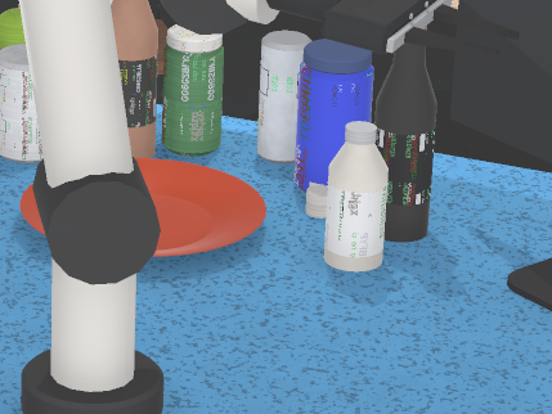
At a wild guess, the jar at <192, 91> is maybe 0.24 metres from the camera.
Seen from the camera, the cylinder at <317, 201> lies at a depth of 2.63 metres.
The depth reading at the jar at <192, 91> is 2.73 metres.
